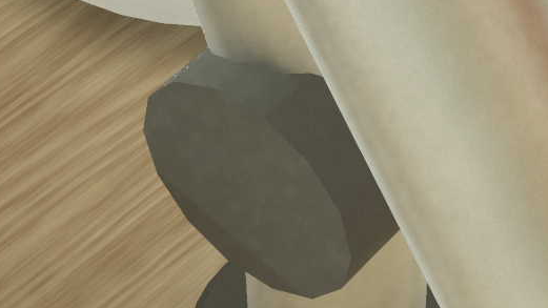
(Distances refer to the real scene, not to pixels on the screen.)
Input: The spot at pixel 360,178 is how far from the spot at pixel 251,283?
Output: They're about 107 mm apart.
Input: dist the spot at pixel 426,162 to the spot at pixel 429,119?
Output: Somewhere around 11 mm.
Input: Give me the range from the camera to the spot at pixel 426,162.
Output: The camera is 476 mm from the spot at pixel 426,162.
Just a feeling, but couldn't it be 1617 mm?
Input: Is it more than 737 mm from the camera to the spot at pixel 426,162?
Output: nope
